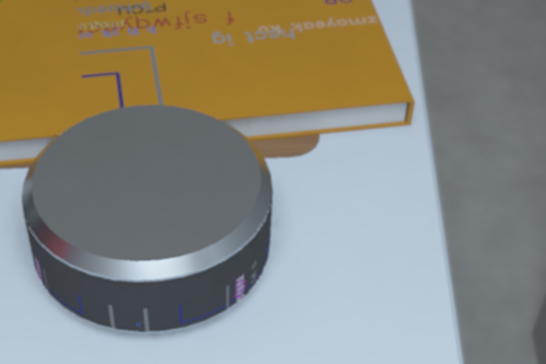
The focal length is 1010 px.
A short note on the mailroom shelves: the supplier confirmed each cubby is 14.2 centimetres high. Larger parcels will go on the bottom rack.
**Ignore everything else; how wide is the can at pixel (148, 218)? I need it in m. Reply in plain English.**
The can at pixel (148, 218): about 0.081 metres.

